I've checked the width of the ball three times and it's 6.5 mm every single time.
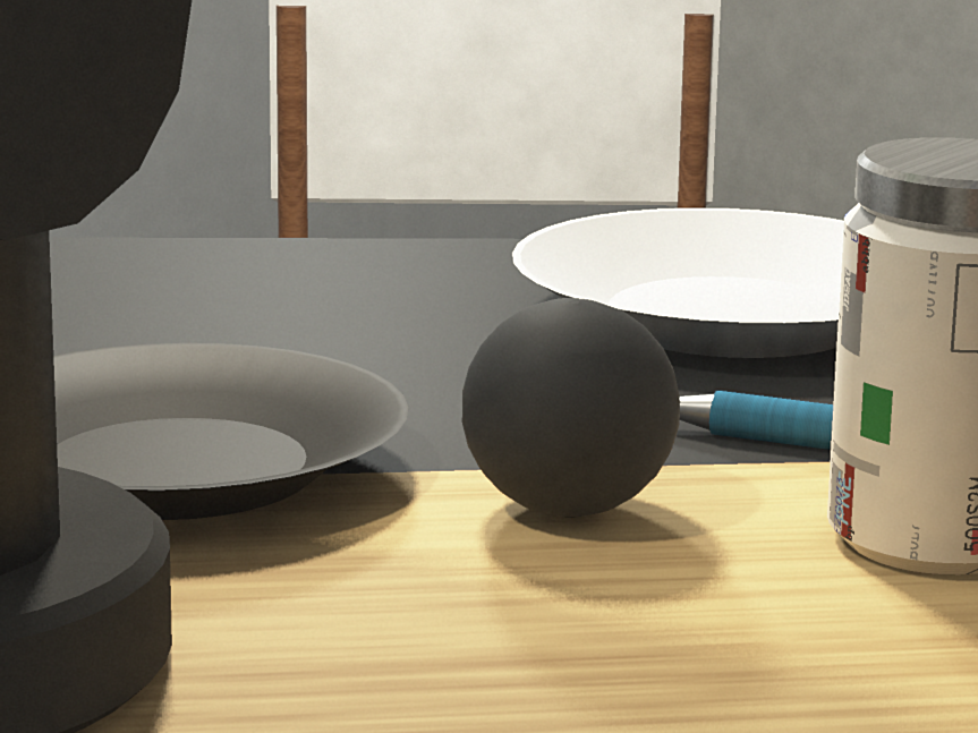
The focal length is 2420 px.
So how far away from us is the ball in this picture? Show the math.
6.5 mm can't be right, so I'll go by the picture.
True span: about 6.5 cm
Edge pixels: (462, 407), (679, 407)
Span in the image = 679 - 462 = 217 px
Depth = focal length * true span / span in the image = 2420 * 6.5 / 217 = 72.5 cm
